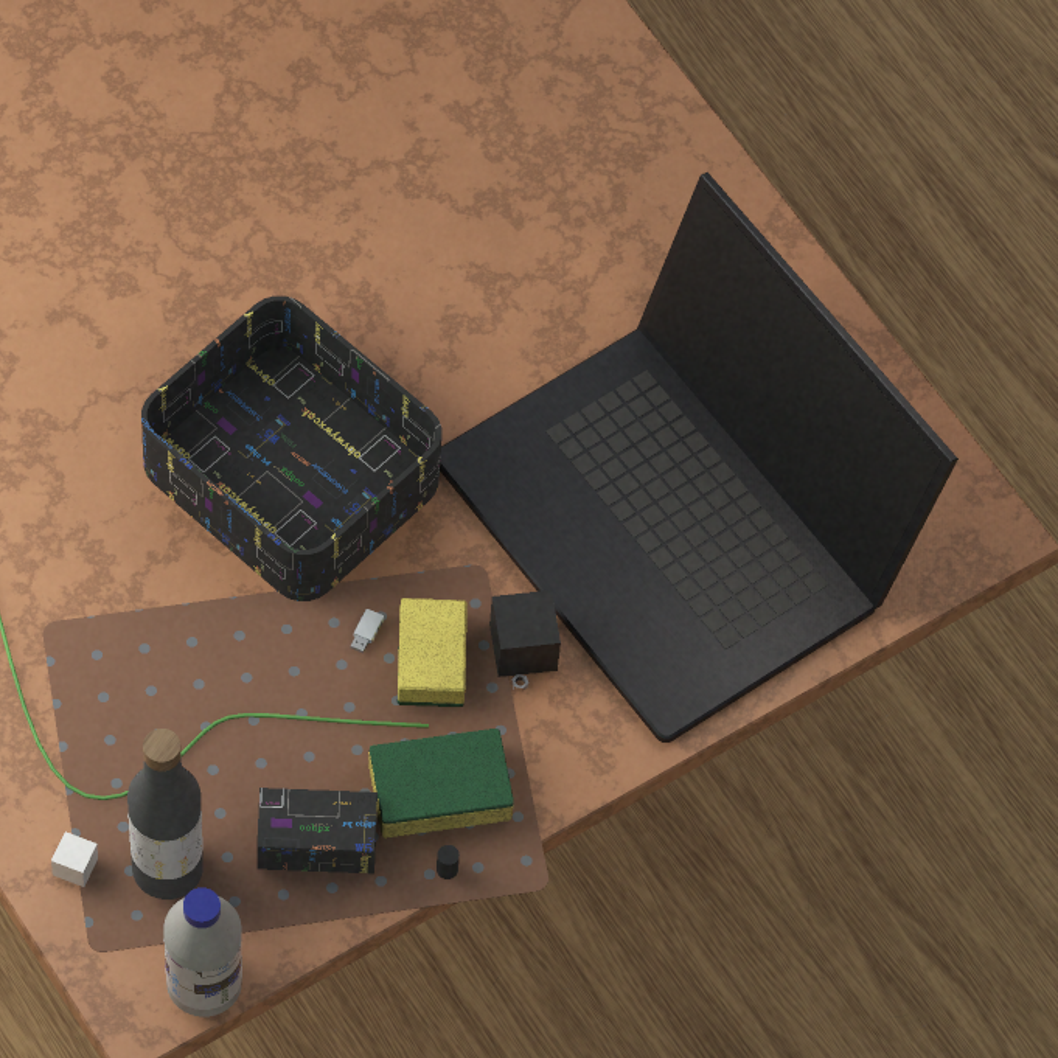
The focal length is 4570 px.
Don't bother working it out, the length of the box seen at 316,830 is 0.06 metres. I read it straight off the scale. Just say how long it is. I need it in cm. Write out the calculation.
True size ≈ 6.0 cm (your figure)
Answer: 6.0 cm
